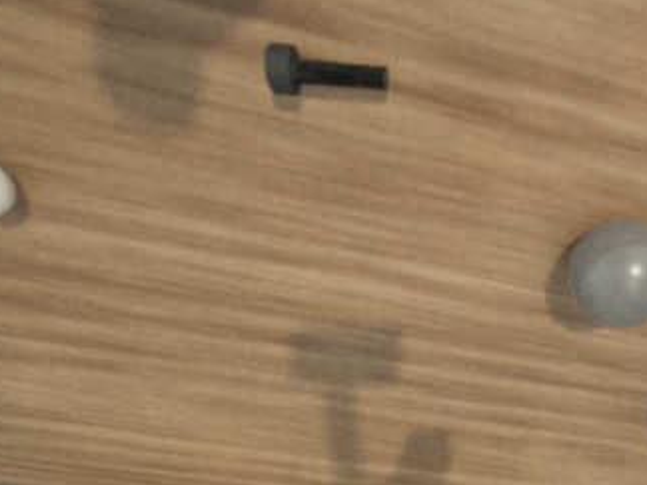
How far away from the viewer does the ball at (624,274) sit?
about 171 mm
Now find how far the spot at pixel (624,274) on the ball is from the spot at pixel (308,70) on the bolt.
about 126 mm
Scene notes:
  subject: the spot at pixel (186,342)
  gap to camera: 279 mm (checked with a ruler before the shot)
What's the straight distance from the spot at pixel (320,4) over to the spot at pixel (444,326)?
about 131 mm
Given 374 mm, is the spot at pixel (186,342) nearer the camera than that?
yes
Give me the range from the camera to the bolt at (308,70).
about 198 mm
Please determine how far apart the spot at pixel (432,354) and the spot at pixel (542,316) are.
about 56 mm
